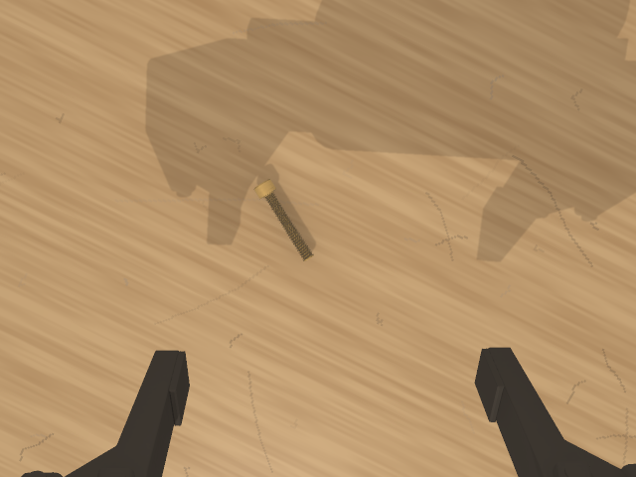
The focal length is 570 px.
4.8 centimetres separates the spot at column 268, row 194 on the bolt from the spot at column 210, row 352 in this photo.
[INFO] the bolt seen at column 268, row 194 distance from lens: 15 centimetres
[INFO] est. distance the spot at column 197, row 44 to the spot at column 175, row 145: 2.7 centimetres
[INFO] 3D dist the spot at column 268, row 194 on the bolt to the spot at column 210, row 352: 4.8 centimetres
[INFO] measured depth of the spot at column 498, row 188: 15.3 centimetres
